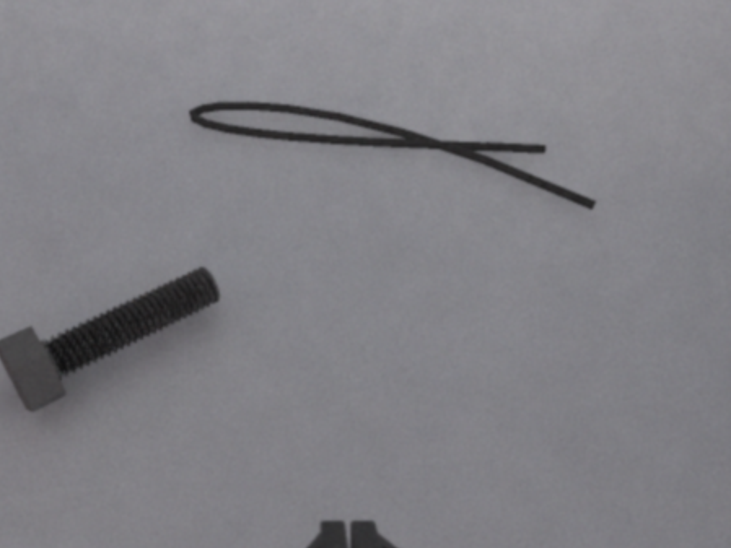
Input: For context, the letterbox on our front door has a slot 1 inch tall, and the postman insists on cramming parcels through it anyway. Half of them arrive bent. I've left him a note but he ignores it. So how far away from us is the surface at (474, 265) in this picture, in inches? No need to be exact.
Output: approximately 14 inches
